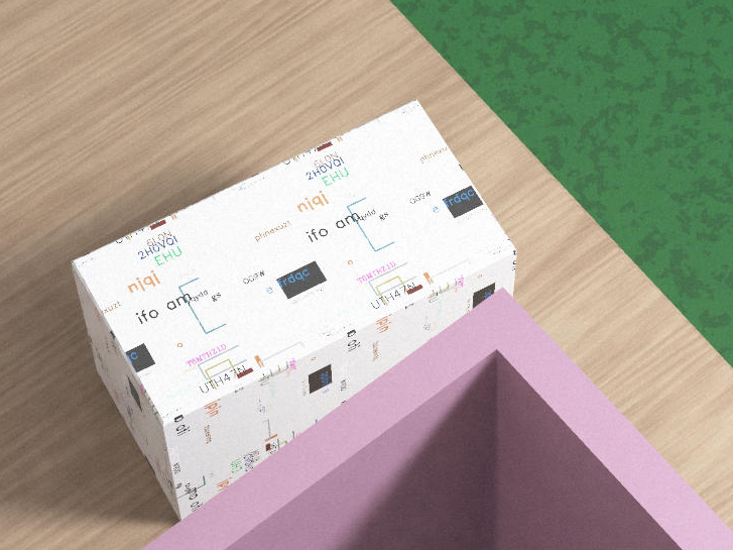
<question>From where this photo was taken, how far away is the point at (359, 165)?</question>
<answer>approx. 776 millimetres</answer>
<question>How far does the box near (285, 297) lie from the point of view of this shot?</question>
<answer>approx. 753 millimetres</answer>
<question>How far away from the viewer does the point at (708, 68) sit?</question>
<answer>approx. 1693 millimetres</answer>
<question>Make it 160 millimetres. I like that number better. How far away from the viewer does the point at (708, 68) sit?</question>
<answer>approx. 1693 millimetres</answer>
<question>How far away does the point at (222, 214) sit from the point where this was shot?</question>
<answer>approx. 768 millimetres</answer>
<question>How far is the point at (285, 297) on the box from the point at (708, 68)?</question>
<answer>approx. 987 millimetres</answer>
